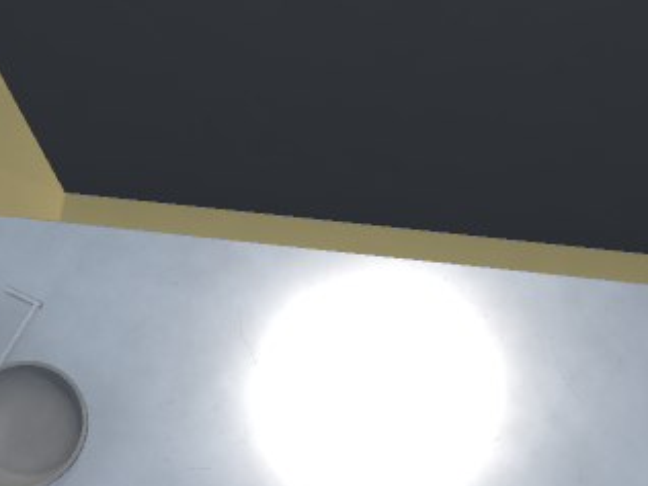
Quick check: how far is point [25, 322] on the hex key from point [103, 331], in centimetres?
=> 5.6
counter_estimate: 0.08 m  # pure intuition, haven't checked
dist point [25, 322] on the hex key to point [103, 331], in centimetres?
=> 5.6
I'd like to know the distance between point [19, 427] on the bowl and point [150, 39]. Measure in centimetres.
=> 55.3
